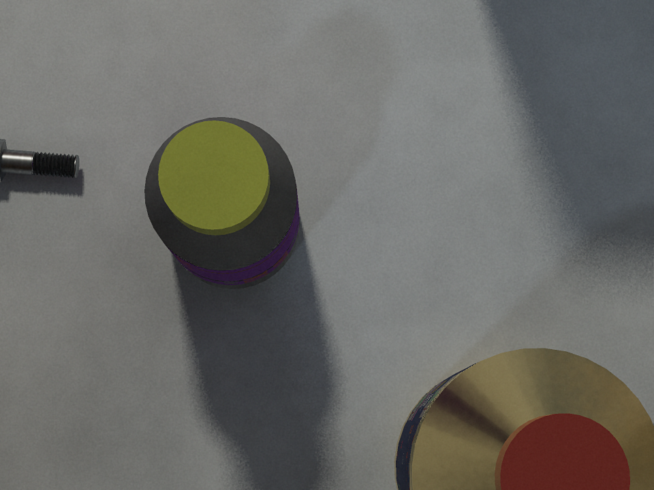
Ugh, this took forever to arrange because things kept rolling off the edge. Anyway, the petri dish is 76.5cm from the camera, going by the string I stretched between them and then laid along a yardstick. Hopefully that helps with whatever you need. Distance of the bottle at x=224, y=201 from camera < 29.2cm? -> No
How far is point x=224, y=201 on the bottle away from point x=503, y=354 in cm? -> 8.6
